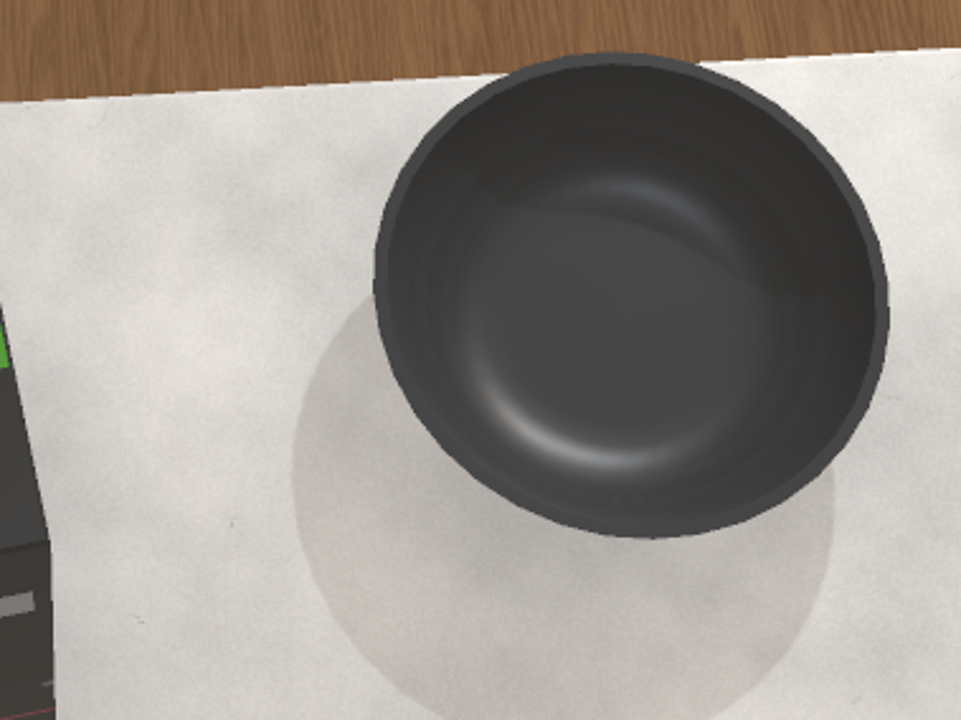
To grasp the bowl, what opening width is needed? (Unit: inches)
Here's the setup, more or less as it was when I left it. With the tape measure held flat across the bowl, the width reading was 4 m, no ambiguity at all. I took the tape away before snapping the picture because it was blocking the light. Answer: Roughly 4 inches. The 4 m figure must have the wrong number or unit.
